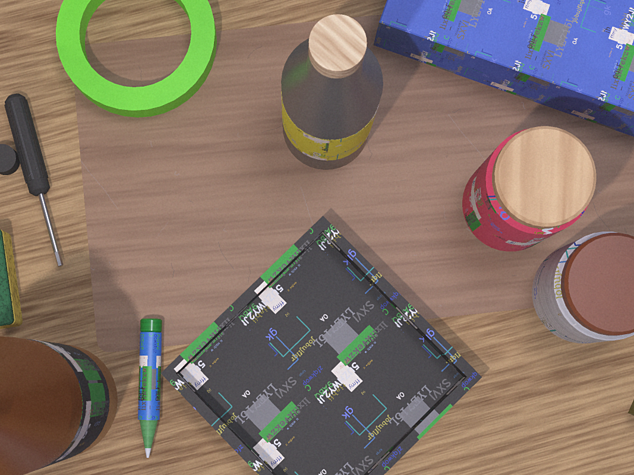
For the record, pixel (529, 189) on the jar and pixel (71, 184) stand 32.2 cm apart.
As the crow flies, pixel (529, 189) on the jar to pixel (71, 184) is 32.2 cm.
